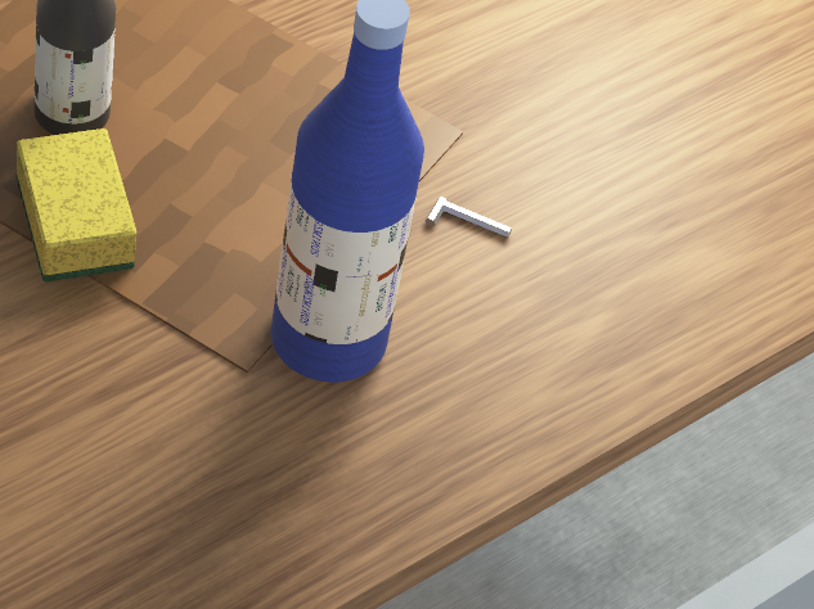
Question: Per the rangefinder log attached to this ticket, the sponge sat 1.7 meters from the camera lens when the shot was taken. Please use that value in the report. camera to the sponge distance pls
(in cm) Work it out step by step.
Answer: Distance from the camera = 170.0 cm (from the question)
Answer: 170.0 cm
